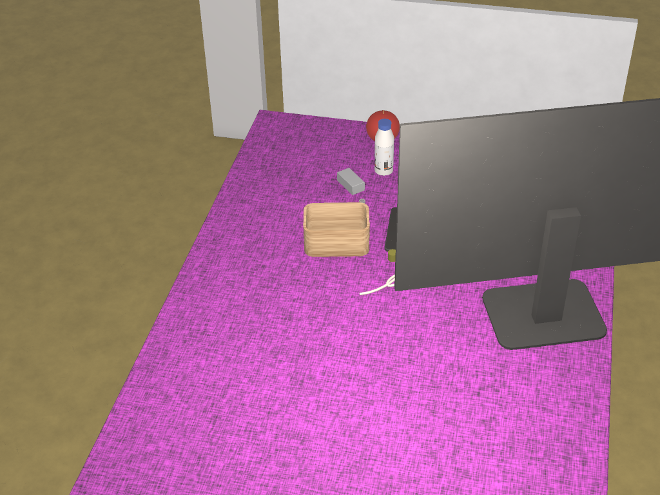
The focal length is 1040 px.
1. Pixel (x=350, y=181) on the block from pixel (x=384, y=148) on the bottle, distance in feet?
0.4
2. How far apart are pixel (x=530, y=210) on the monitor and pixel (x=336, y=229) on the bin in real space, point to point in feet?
1.8
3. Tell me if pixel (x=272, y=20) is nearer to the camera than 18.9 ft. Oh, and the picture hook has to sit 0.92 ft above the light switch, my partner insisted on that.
Yes
